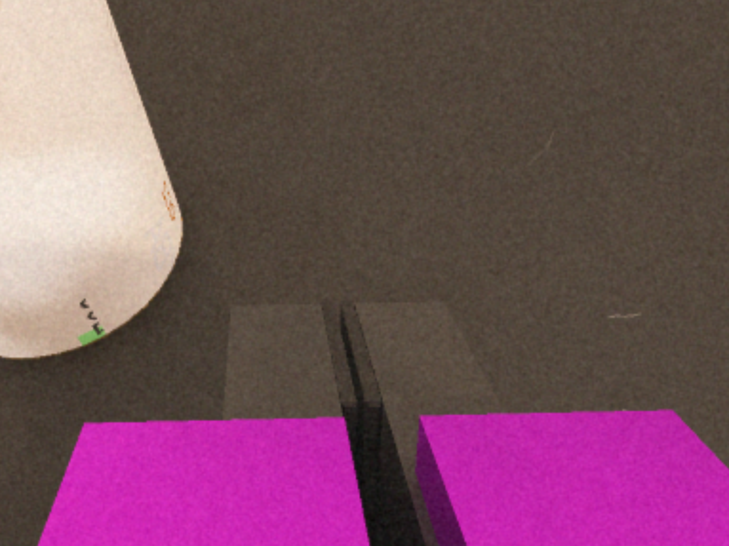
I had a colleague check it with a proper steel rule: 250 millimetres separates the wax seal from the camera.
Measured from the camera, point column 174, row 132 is 245 millimetres away.
